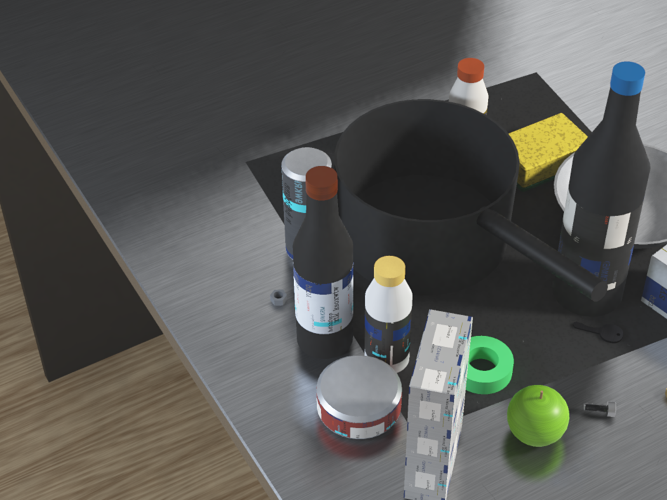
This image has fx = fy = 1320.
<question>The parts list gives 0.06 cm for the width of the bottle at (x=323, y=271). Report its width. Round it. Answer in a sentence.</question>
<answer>It looks closer to 0.06 m, so I'd double-check that 0.06 cm.</answer>
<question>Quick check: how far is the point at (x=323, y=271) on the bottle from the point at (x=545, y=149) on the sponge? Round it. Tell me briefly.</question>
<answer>approx 0.4 m</answer>
